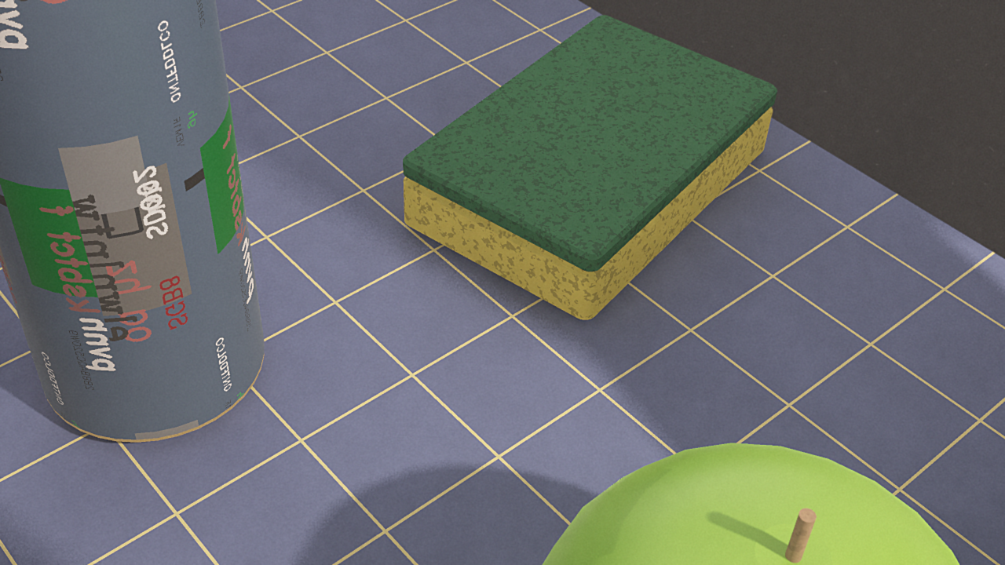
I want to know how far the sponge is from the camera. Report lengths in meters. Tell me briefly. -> Somewhere near 0.329 meters.
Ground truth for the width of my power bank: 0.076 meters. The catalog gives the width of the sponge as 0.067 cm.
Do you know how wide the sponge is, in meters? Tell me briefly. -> It looks closer to 0.067 meters, so I'd double-check that 0.067 cm.
